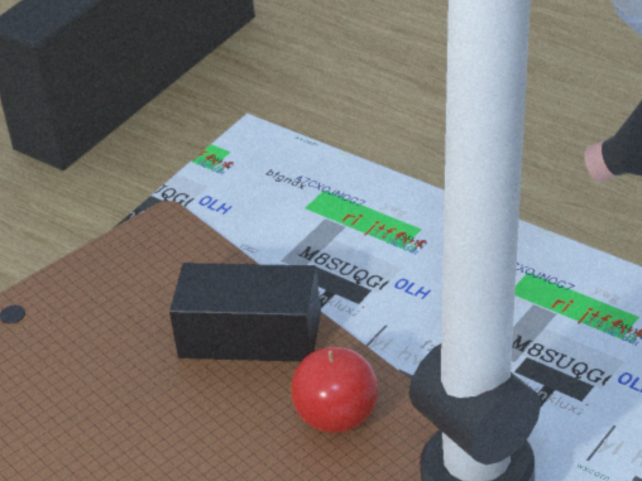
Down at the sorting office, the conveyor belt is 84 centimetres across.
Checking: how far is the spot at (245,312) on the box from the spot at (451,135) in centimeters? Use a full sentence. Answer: The direct distance between the spot at (245,312) on the box and the spot at (451,135) works out to 36.4 cm.
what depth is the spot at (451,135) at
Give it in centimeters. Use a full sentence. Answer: The distance between the lens and the spot at (451,135) is 113.7 cm.
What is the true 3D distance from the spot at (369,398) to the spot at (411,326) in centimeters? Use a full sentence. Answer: The direct distance between the spot at (369,398) and the spot at (411,326) works out to 13 cm.
